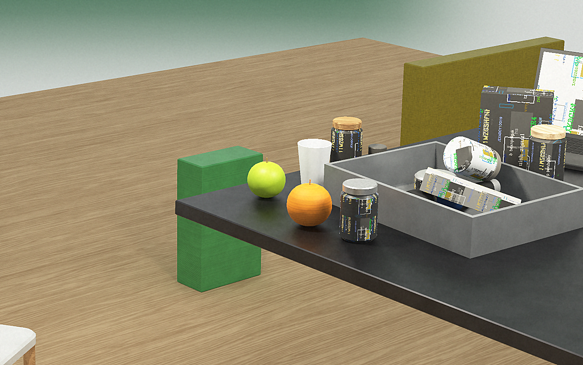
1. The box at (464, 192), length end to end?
around 0.16 m
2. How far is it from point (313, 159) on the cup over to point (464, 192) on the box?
Roughly 0.34 m in a straight line.
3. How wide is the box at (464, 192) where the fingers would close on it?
Around 0.05 m across.
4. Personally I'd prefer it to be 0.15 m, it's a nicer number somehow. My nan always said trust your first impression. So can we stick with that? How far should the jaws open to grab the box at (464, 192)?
About 0.05 m.
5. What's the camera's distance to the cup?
Somewhere near 2.88 m.
